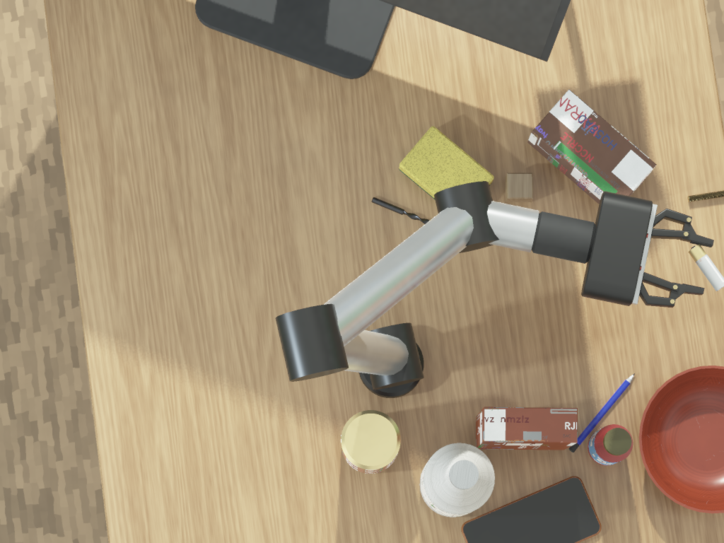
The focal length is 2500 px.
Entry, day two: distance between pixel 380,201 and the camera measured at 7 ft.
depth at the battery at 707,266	6.2 ft
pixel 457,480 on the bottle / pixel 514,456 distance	0.8 ft
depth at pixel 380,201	7 ft
